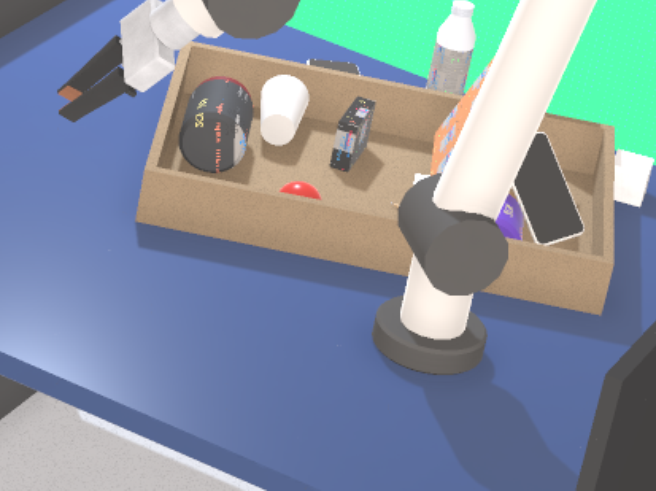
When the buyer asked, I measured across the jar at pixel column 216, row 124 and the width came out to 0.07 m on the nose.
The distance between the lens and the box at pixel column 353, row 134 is 3.55 m.
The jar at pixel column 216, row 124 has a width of 0.07 m.
